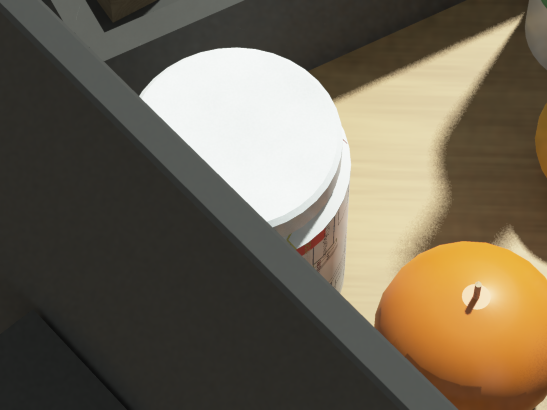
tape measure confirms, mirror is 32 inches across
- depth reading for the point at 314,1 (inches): 35.3
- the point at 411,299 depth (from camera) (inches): 32
